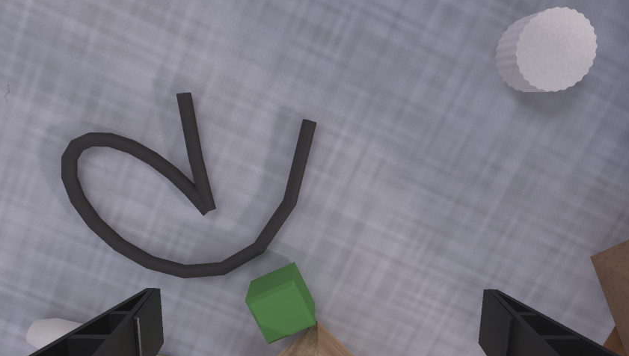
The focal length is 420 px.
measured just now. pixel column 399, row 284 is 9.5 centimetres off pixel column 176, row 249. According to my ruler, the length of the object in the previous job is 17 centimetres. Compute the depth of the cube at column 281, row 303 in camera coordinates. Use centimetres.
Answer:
Roughly 15.8 centimetres.
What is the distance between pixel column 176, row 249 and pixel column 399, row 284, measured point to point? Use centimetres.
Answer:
9.5 centimetres.
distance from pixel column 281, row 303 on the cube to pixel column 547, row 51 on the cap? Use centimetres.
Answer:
Roughly 13.1 centimetres.
